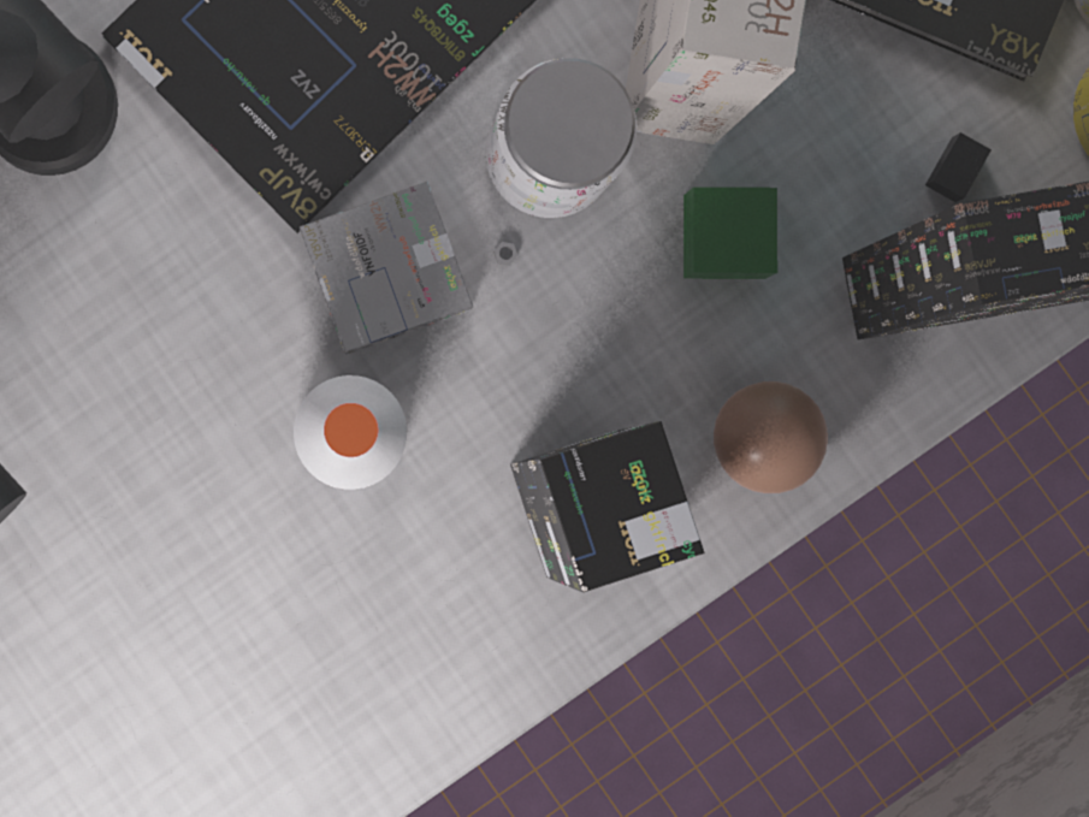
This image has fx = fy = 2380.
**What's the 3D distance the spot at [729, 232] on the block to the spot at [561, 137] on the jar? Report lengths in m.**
0.15

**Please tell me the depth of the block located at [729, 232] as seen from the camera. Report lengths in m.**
1.41

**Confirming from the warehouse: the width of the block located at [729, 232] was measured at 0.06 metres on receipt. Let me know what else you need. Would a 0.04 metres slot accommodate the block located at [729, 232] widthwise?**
No

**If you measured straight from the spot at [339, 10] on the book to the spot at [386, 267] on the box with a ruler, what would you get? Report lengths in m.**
0.18

